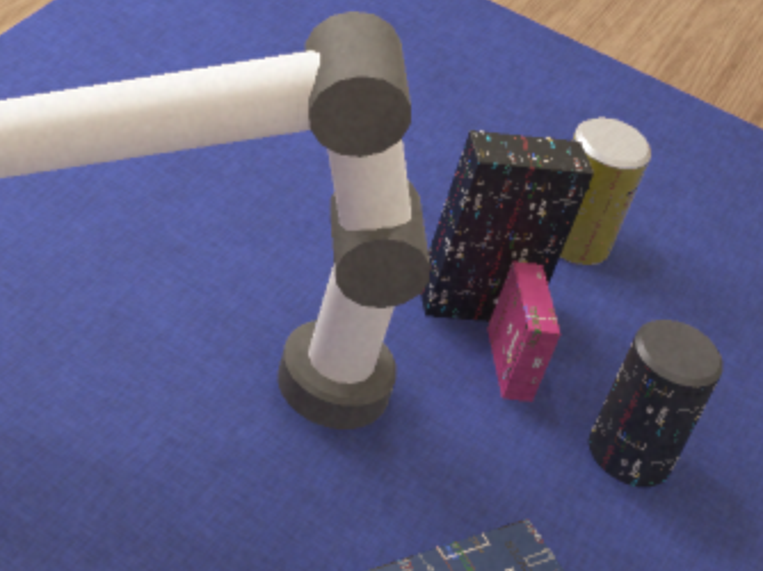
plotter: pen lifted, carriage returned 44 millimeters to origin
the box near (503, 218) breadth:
99 millimeters
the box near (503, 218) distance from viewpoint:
1279 millimeters
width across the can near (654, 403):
63 millimeters
